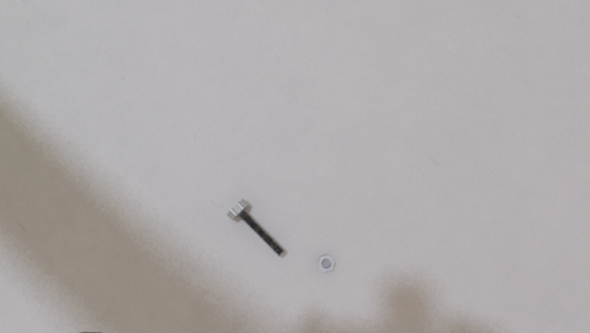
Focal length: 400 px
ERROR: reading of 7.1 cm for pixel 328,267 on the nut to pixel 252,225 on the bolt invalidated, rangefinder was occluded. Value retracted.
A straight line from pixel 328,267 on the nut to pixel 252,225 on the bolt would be 7.3 cm long.
